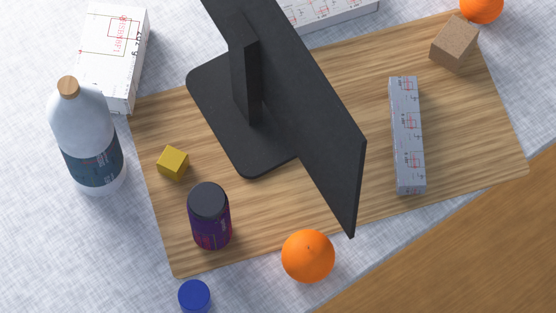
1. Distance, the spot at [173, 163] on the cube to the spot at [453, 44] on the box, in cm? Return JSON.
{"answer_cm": 49}
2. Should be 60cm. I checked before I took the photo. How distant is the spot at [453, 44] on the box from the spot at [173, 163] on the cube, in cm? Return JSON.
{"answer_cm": 60}
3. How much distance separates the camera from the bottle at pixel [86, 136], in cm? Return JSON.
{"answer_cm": 222}
